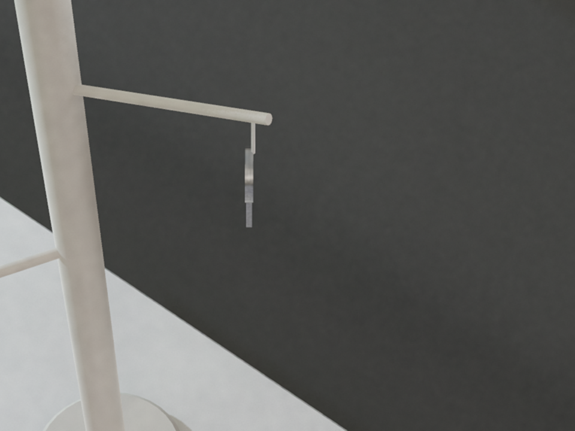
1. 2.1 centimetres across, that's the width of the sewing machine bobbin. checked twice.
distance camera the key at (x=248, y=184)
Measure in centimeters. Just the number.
72.5
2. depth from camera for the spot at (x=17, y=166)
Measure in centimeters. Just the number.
146.6
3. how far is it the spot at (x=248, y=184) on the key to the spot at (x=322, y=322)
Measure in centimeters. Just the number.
57.3
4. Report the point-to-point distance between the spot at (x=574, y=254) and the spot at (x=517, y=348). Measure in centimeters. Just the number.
13.6
